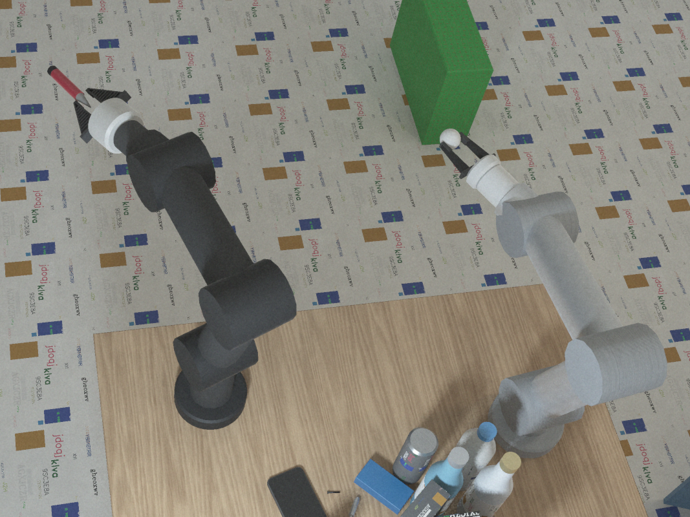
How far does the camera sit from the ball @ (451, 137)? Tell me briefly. Measured from the camera, the ball @ (451, 137) is 198 centimetres away.
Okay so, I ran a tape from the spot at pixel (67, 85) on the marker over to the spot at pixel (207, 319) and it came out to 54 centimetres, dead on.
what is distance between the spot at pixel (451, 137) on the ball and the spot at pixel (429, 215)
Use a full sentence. In the real scene, the spot at pixel (451, 137) on the ball and the spot at pixel (429, 215) are separated by 135 centimetres, point to point.
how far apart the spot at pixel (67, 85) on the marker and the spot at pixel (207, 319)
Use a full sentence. In the real scene, the spot at pixel (67, 85) on the marker and the spot at pixel (207, 319) are separated by 54 centimetres, point to point.
